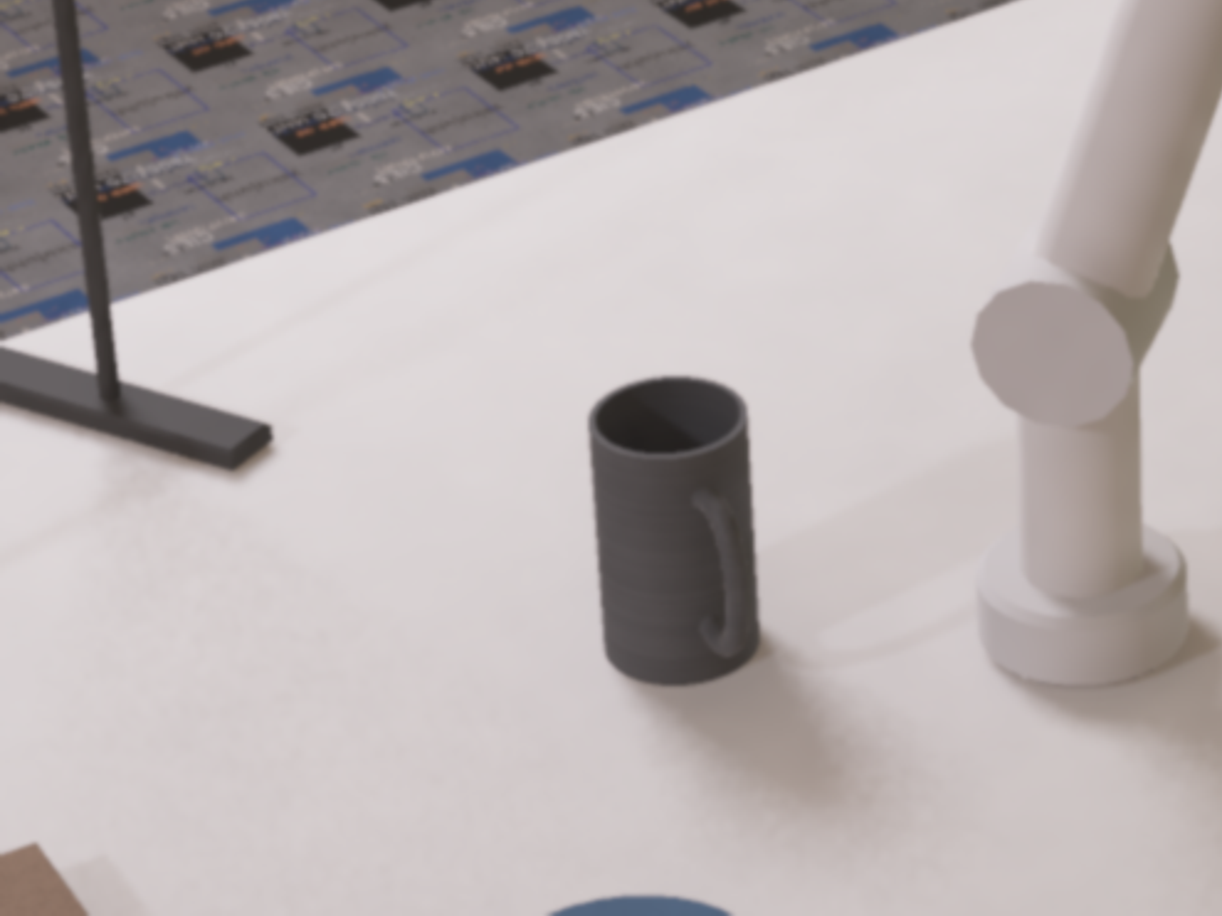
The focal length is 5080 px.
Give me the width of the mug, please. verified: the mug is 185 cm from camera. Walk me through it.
Distance ≈ 185.0 cm (given)
Edge pixels: (596, 535), (754, 526)
Size in the image = √((754 − 596)² + (535 − 526)²) = 158 px
Physical size = distance × size in the image ÷ focal length = 185.0 × 158 ÷ 5080 = 5.8 cm
